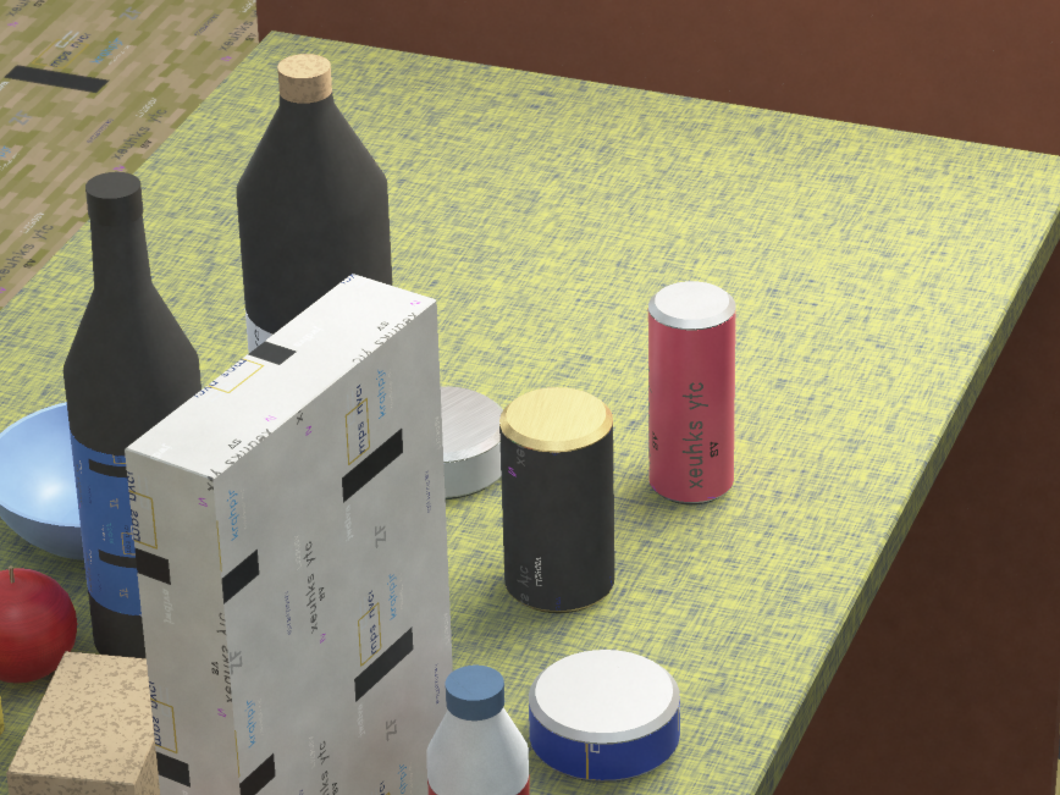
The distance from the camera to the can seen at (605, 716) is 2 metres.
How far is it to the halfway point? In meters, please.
1

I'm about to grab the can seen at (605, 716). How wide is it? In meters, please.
0.08

